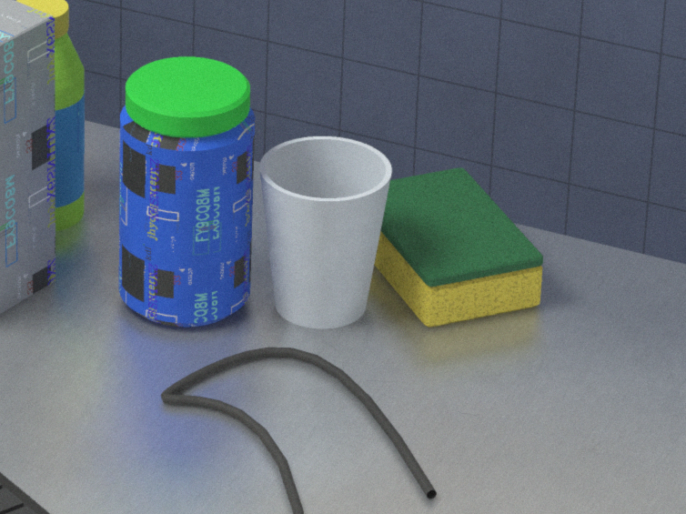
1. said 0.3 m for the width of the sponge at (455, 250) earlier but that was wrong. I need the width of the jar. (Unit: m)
0.07 m
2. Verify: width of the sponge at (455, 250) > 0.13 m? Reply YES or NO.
NO
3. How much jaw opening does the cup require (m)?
0.06 m
